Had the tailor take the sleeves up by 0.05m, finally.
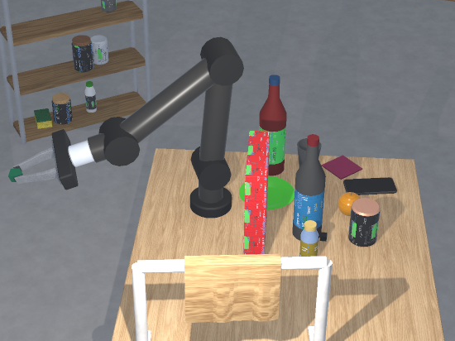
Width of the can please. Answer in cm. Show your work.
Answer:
Distance from the camera ≈ 244.3 cm
Endpoints: (350, 221), (378, 224)
Size in pixels = √((378 - 350)² + (224 - 221)²) = 28 px
Focal length ≈ 960 px
Actual size = distance from the camera · size in pixels / focal length = 244.3 · 28 / 960 = 7.1 cm
